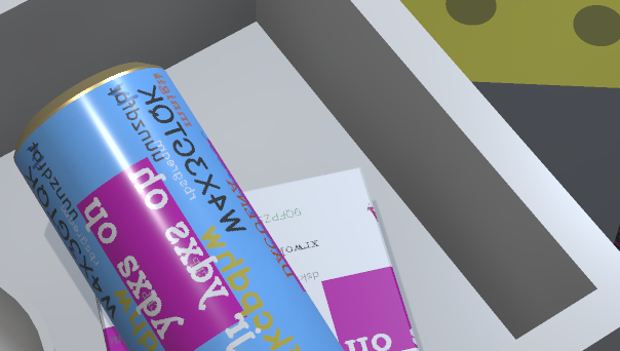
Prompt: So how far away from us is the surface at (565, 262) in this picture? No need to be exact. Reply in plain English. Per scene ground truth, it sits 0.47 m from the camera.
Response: I'll go with the given 0.47 m.

